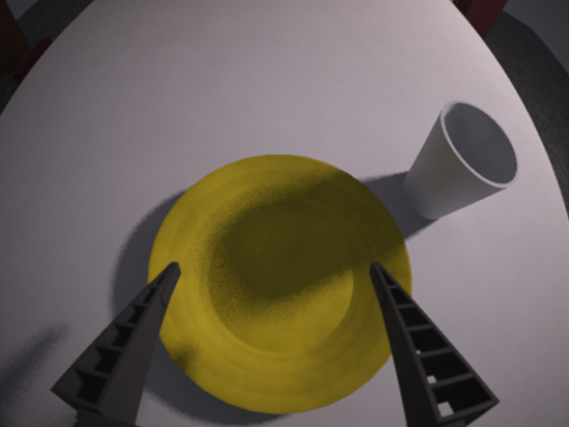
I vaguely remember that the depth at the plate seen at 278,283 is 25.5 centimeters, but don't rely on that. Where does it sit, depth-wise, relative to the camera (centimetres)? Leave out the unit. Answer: 21
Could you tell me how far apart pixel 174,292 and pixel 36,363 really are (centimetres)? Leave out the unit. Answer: 18.9
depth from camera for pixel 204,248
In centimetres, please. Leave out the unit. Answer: 21.3
